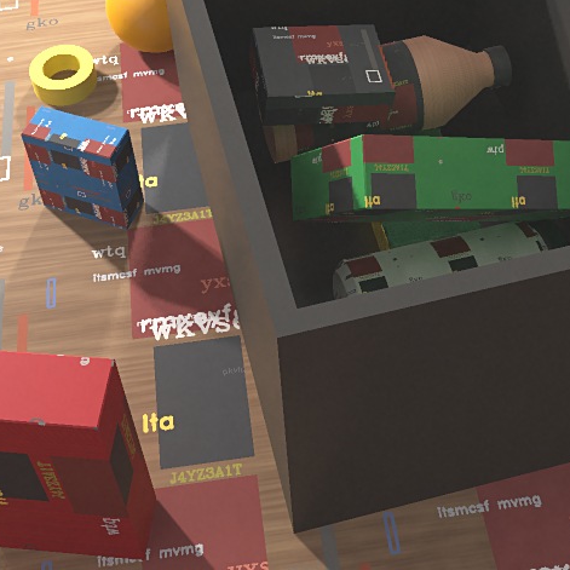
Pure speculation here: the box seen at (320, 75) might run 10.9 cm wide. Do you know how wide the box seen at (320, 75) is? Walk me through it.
Depth ~ 71.7 cm
Endpoints: (253, 77), (389, 71)
Span in the image = sqrt((389 - 253)**2 + (77 - 71)**2) = 136 px
Focal length ~ 1090 px
Real span = depth * span in the image / focal length = 71.7 * 136 / 1090 = 8.9 cm
